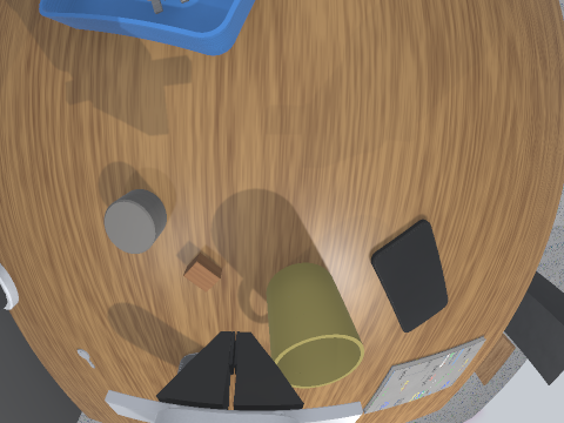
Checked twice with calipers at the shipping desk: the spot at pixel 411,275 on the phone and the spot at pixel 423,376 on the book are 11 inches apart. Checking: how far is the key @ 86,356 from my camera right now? ~10.5 inches
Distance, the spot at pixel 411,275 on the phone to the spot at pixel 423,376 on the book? 11 inches
